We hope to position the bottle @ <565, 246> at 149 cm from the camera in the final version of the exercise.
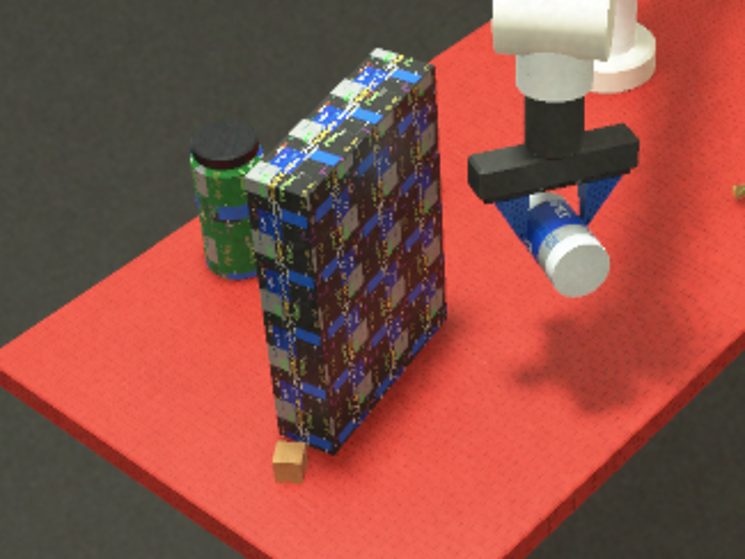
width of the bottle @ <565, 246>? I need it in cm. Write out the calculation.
Distance from the camera ≈ 152.7 cm
Edges: (537, 262), (585, 225)
Size in the image = √((585 - 537)² + (262 - 225)²) = 61 px
Focal length ≈ 1830 px
Real size = distance from the camera · size in the image / focal length = 152.7 · 61 / 1830 = 5.1 cm
